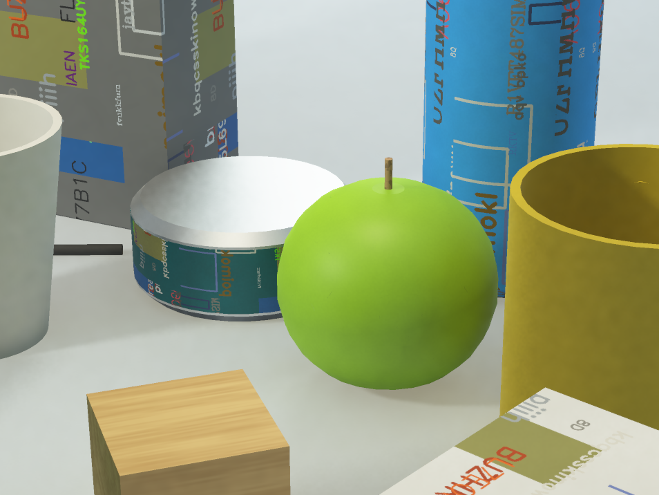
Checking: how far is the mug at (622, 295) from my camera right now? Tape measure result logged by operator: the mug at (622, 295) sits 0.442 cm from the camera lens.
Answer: Roughly 0.442 m. The 0.442 cm figure must have the wrong number or unit.
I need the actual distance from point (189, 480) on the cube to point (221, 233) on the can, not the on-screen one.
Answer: Roughly 0.171 m.
